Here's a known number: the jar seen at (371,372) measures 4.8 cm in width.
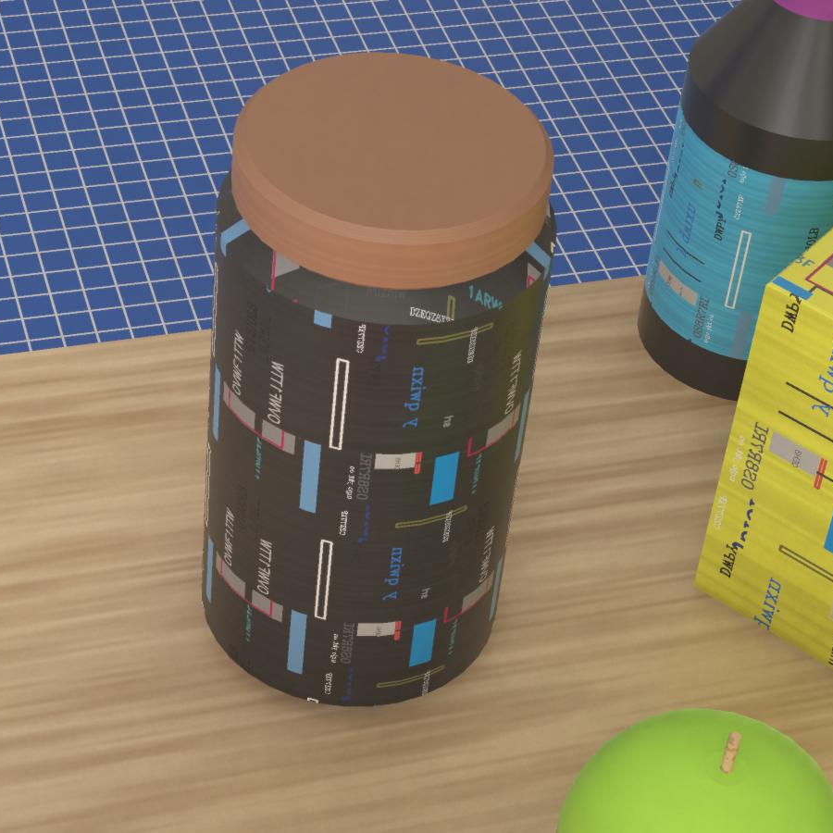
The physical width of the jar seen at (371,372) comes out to 4.8 cm.
